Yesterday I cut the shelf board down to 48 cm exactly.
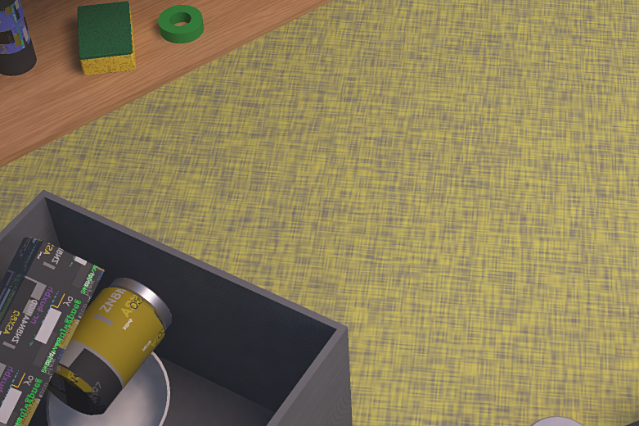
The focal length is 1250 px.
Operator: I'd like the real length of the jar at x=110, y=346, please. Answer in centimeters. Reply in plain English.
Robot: Approximately 14.5cm.
